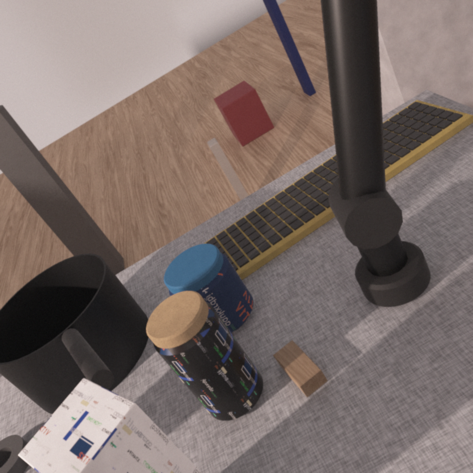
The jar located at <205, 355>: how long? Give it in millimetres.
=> Approx. 147 millimeters
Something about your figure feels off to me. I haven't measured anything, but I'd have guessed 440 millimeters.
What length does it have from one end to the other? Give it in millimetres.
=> Approx. 147 millimeters
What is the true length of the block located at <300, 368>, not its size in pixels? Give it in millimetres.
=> Approx. 61 millimeters
